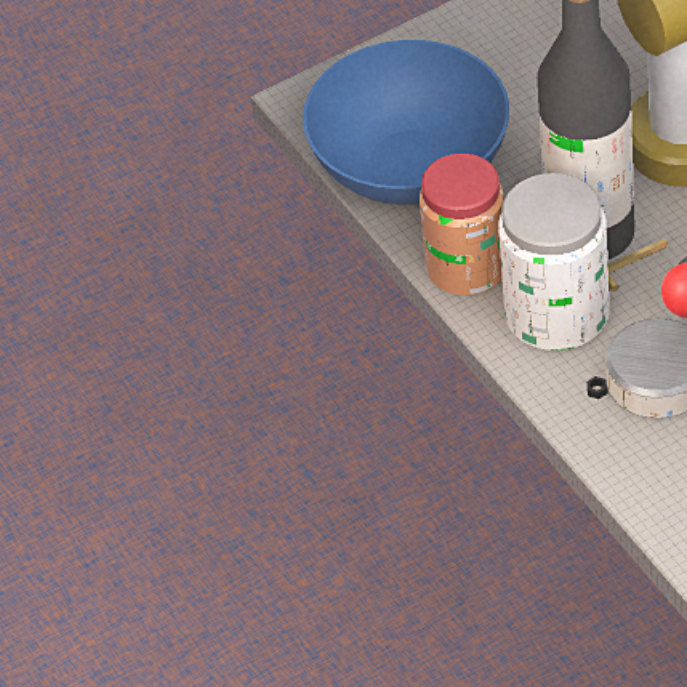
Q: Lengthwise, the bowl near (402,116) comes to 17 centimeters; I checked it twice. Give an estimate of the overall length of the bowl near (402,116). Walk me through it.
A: Physical size ≈ 17.0 cm, as given
No estimate is needed, so the answer is 17.0 cm.
